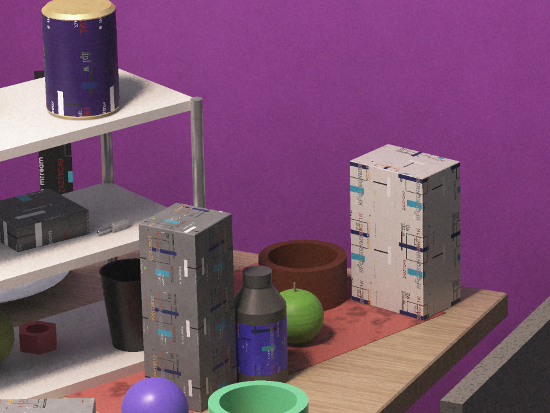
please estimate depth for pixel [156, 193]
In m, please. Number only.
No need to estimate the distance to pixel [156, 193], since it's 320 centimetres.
3.2
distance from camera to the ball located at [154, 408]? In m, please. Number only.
2.48
